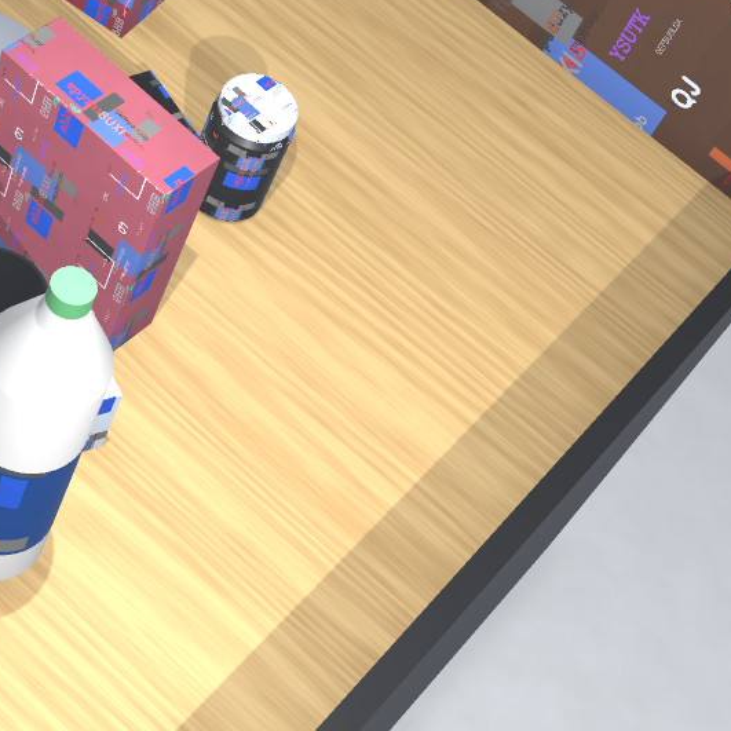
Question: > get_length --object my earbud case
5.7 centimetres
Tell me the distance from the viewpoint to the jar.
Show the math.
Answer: Physical size ≈ 13.3 cm
Edges: (210, 215), (271, 79)
Apparent size = √((271 − 210)² + (215 − 79)²) = 149 px
Focal length ≈ 1900 px
Distance = focal length × physical size / apparent size = 1900 × 13.3 / 149 = 169.6 cm
